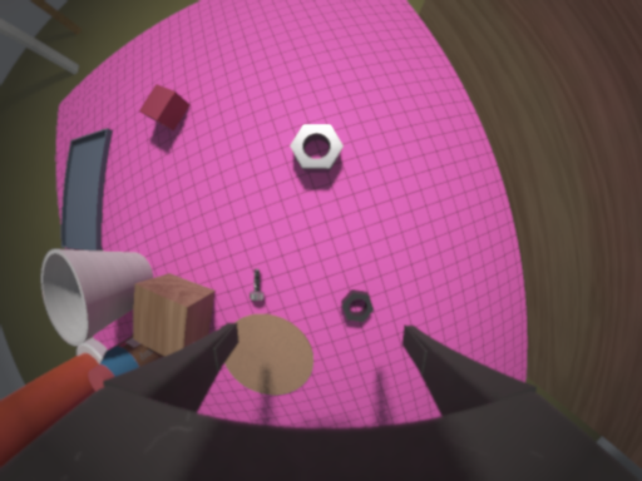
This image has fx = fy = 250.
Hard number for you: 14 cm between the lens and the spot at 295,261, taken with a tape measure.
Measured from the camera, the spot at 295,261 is 14 cm away.
